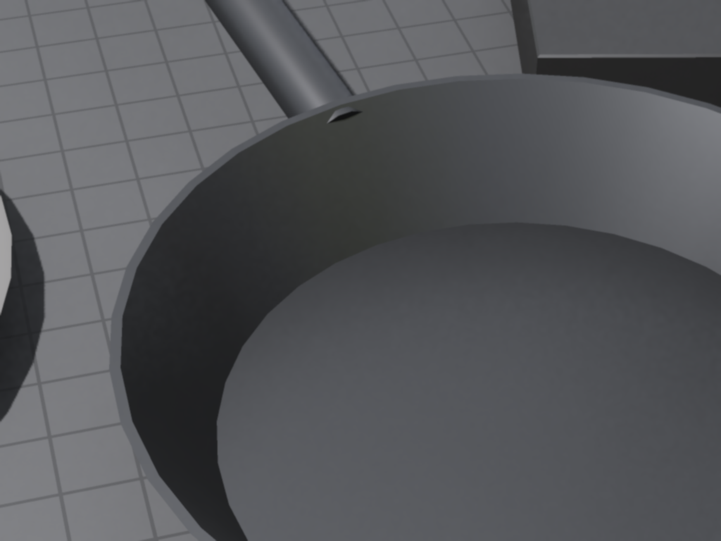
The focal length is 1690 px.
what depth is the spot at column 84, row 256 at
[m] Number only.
0.552
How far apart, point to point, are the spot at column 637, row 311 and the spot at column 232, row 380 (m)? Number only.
0.129
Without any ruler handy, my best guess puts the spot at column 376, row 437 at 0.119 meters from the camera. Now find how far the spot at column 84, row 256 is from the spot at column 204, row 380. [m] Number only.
0.084
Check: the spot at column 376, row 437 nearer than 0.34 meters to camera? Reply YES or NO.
NO
